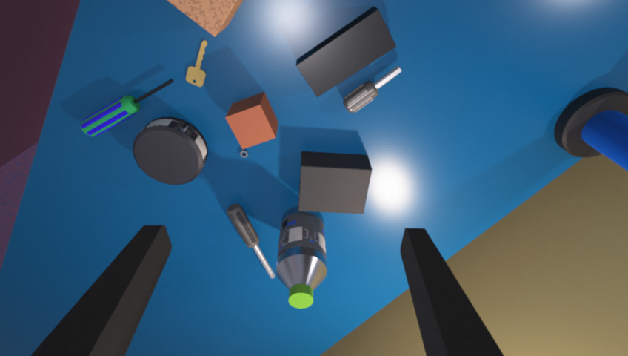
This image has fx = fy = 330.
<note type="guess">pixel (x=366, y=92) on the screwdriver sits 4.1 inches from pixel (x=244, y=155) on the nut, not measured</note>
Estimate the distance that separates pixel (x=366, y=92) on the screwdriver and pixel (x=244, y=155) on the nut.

Approx. 7.2 inches.

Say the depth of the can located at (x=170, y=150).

Approx. 15.8 inches.

